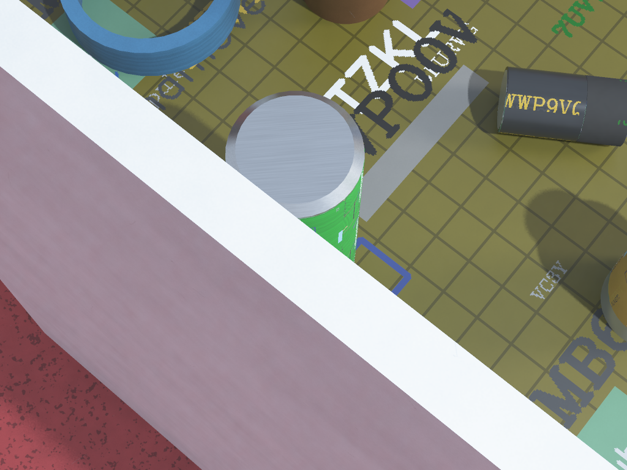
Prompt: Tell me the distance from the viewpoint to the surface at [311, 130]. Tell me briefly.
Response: Along the camera's viewing axis, the surface at [311, 130] is 43.2 cm out.

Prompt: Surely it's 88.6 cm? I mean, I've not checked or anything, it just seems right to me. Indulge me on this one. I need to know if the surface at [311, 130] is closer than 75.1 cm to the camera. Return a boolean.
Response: true

